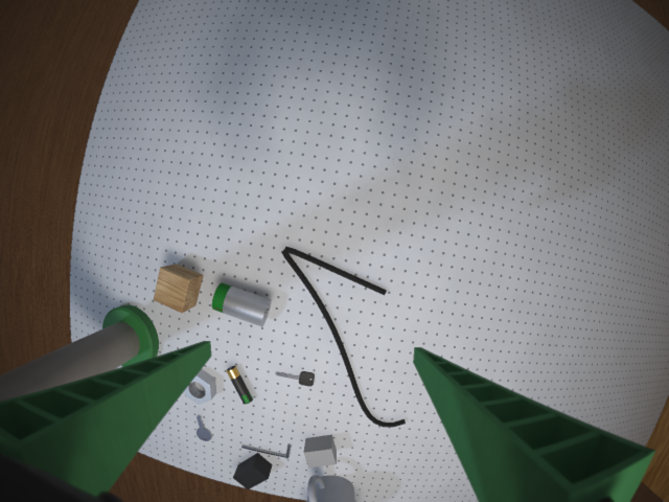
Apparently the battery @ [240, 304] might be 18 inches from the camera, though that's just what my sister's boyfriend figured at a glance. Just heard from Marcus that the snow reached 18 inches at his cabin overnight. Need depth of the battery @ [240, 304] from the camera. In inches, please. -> It's 13 inches away.
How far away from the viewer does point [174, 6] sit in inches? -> It's about 13.4 inches away.
